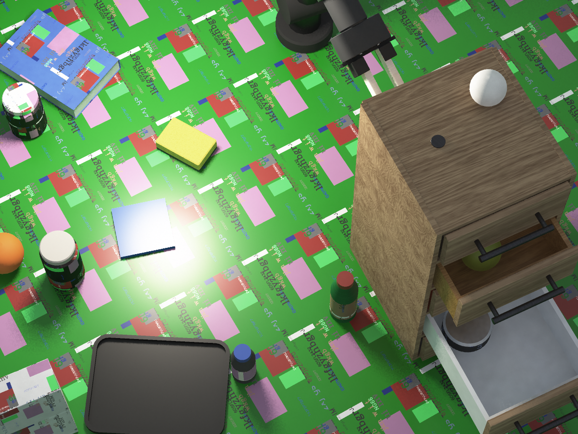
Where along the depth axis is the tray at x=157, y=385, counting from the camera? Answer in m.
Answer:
~2.58 meters
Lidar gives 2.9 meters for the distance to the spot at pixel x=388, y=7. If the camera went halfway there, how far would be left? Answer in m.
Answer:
1.45 meters
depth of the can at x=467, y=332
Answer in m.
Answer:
~2.43 meters
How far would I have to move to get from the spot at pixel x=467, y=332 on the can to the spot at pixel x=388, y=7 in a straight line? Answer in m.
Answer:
~0.78 meters
